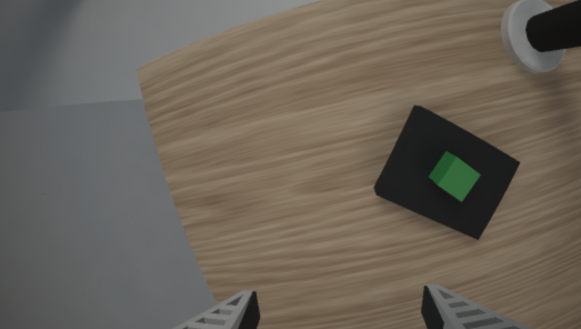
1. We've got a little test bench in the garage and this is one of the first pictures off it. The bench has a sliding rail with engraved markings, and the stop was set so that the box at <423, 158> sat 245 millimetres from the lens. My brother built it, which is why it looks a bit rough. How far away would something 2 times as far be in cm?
49
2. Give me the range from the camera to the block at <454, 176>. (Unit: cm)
21.8
